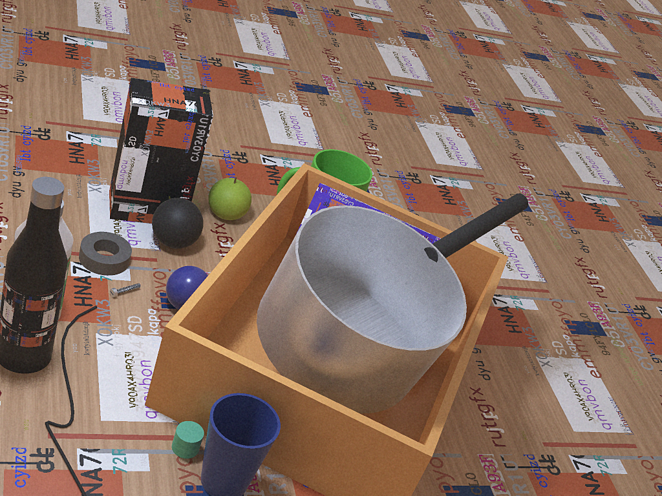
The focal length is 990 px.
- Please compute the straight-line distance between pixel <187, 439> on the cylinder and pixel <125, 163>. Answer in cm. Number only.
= 40.4
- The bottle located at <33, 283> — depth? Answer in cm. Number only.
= 99.4
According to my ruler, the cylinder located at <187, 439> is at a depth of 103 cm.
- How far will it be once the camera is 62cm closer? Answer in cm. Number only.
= 41
